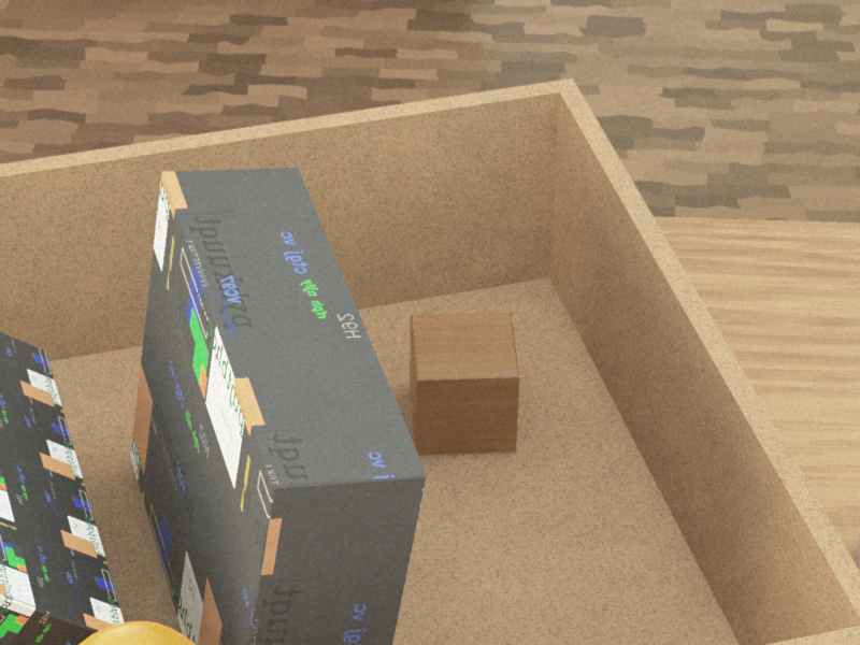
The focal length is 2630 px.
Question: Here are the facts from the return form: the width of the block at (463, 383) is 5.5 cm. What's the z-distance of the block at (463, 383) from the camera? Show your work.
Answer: True span ≈ 5.5 cm (your figure)
Edge pixels: (409, 385), (518, 382)
Span in pixels = √((518 - 409)² + (385 - 382)²) = 109 px
Depth = focal length × true span / span in pixels = 2630 × 5.5 / 109 = 132.7 cm
